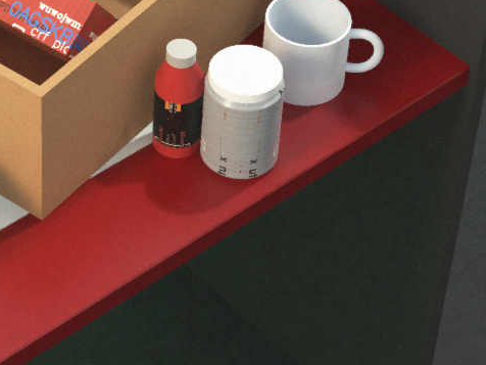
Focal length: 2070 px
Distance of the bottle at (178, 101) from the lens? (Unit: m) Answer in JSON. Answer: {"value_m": 2.07}
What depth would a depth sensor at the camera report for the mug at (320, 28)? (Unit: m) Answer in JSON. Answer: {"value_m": 2.22}
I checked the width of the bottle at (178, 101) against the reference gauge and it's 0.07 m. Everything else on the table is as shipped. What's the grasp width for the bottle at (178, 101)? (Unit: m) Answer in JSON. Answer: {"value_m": 0.07}
